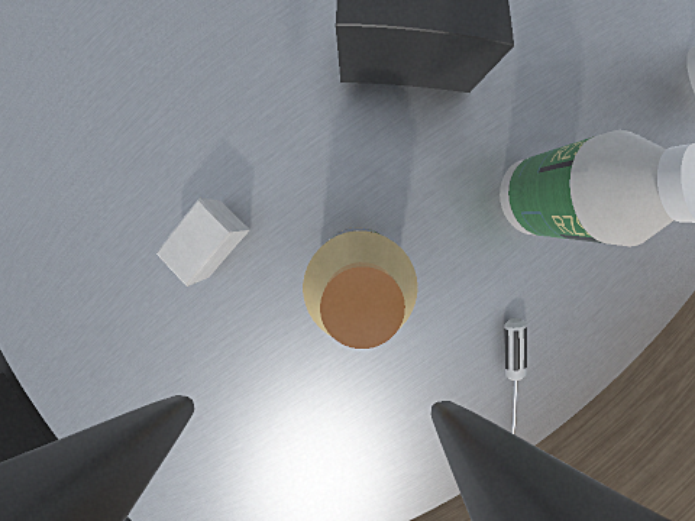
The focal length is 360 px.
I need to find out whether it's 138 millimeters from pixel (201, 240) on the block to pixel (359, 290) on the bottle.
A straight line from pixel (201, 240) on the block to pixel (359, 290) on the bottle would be 119 millimeters long.
